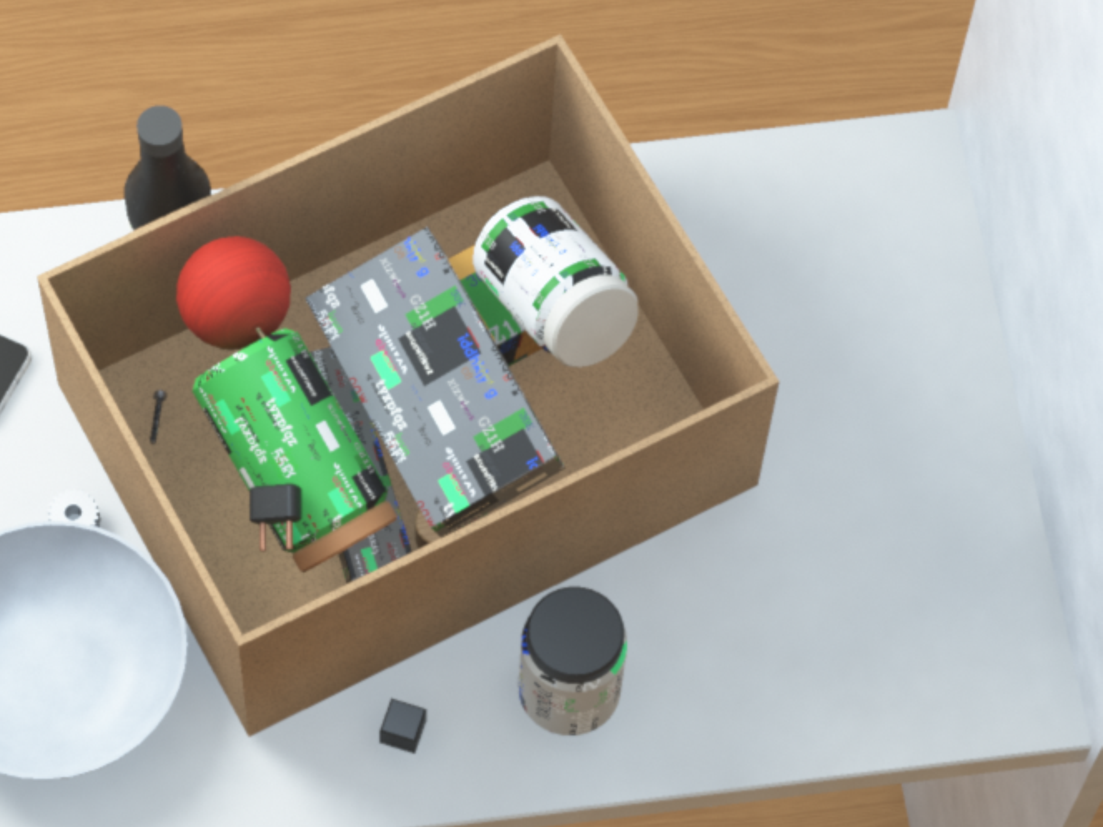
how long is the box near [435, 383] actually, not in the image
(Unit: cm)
Around 19 centimeters
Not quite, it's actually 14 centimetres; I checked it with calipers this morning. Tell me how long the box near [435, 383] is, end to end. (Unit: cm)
14 centimeters
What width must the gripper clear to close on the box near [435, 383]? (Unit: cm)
Around 7 centimeters
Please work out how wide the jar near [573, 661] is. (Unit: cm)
Around 5 centimeters
